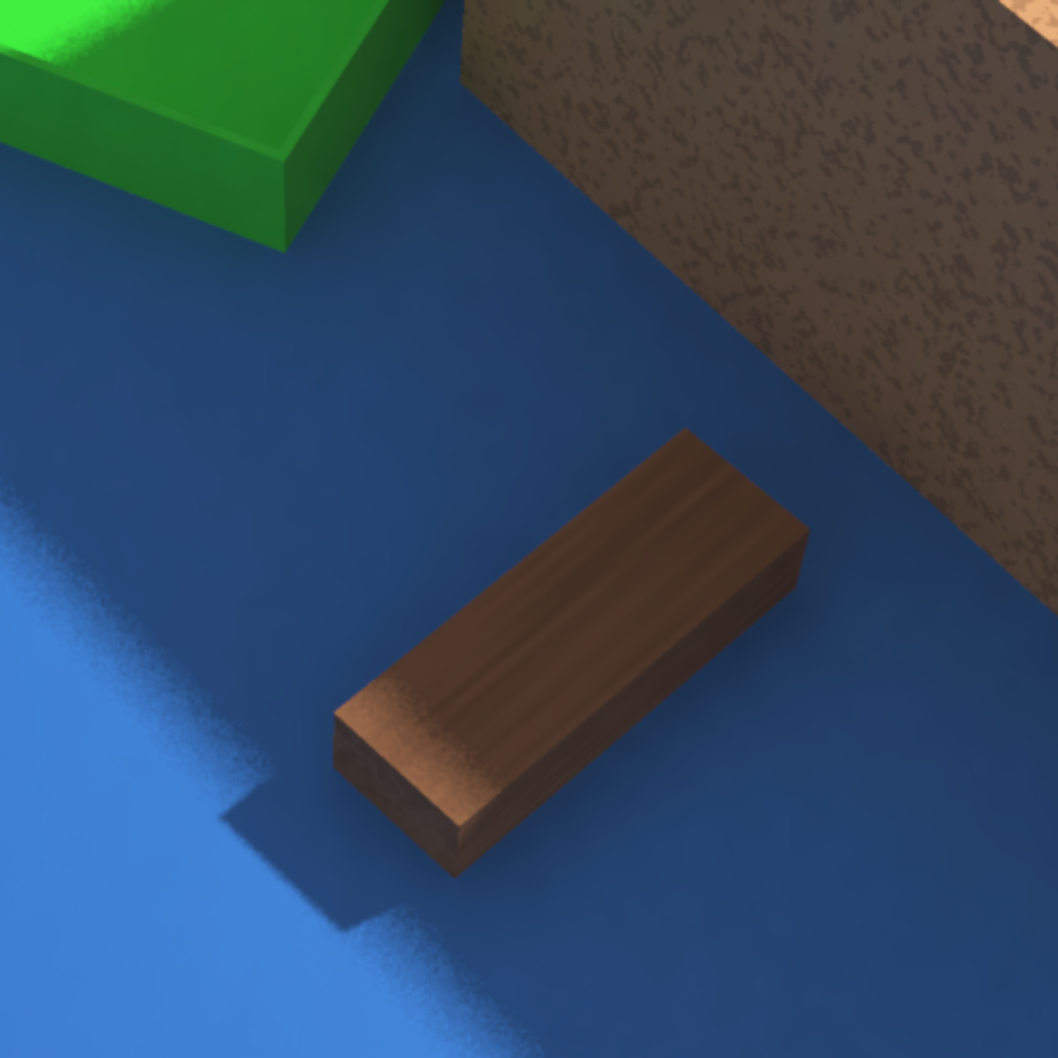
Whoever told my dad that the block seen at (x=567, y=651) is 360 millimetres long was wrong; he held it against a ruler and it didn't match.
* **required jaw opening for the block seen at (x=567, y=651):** 35 millimetres
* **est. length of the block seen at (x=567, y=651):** 91 millimetres
